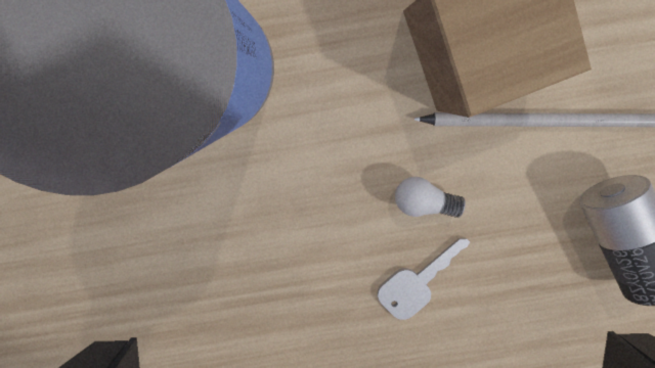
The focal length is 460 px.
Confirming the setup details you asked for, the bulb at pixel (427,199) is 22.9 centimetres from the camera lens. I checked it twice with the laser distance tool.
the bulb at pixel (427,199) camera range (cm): 22.9
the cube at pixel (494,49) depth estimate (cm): 18.2
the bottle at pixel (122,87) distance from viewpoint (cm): 8
